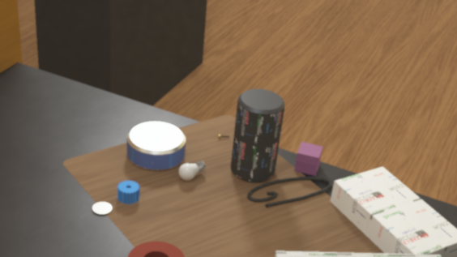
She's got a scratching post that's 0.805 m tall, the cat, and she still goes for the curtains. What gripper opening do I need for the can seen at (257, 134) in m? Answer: ~0.064 m
